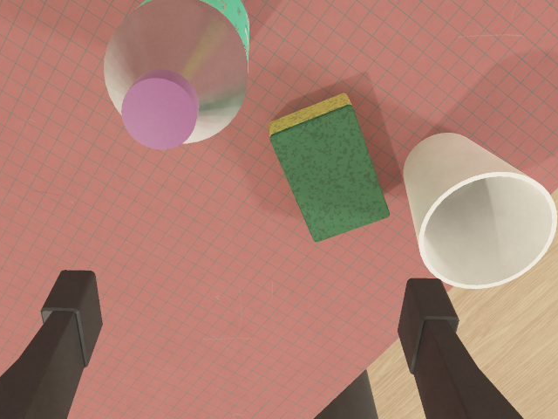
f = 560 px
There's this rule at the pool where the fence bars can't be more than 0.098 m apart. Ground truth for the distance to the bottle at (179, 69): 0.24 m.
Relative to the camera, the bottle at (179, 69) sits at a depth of 0.24 m.
